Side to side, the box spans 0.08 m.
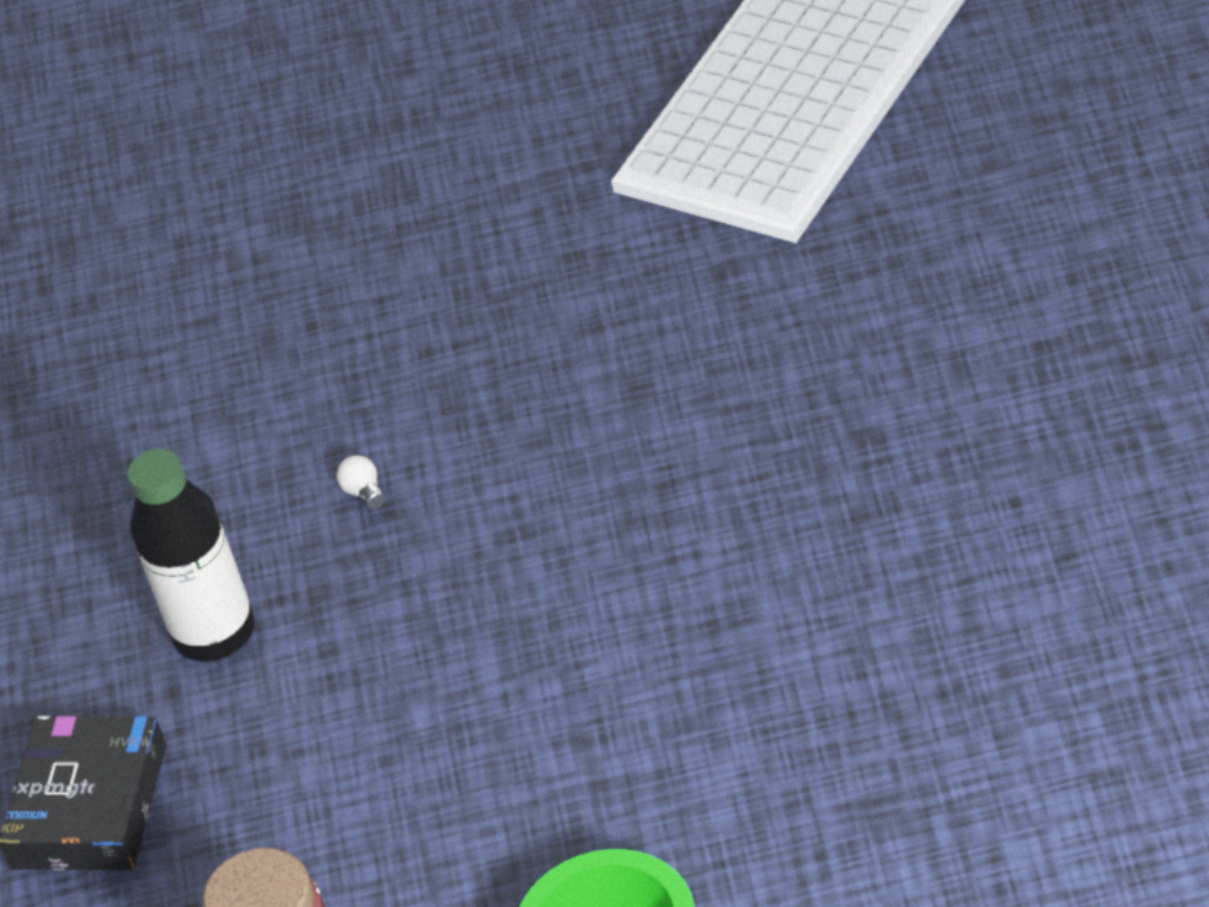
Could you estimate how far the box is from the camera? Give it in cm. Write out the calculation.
True size ≈ 8.0 cm (your figure)
Edge pixels: (17, 776), (148, 810)
Apparent size = √((148 − 17)² + (810 − 776)²) = 135 px
Focal length ≈ 4610 px
Distance = focal length × true size / apparent size = 4610 × 8.0 / 135 = 273.2 cm
